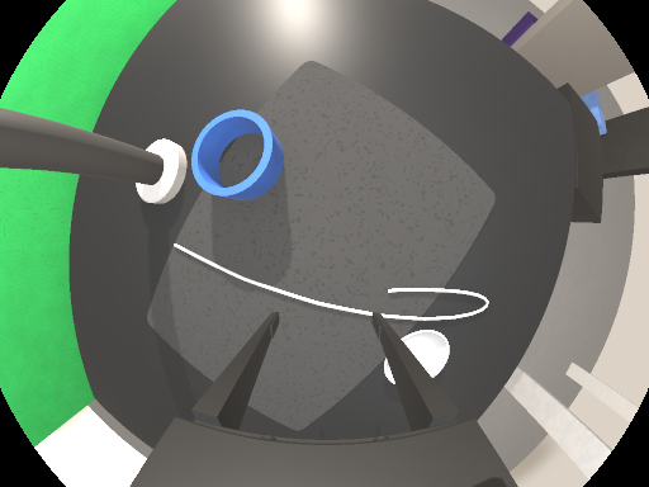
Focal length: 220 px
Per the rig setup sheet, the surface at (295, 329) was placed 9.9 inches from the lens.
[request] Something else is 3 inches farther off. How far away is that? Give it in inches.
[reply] 12.9 inches
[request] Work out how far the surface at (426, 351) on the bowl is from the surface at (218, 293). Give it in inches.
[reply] Around 11 inches
